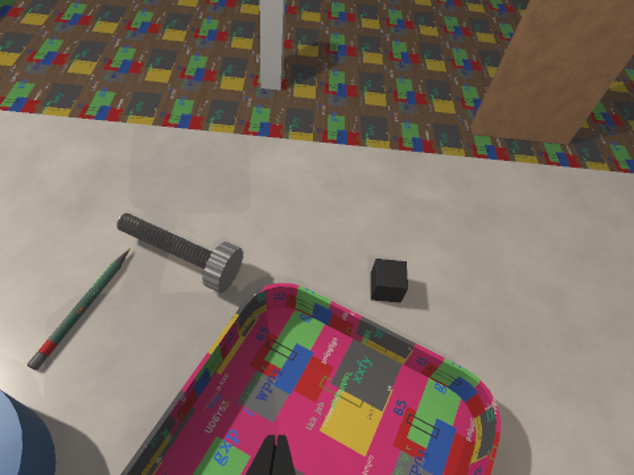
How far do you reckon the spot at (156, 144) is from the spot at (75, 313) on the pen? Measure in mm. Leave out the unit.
190
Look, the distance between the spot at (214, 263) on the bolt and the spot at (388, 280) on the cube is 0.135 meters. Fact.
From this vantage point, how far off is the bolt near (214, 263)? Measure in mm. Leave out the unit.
338
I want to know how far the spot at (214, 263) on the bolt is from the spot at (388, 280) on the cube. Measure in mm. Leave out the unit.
135
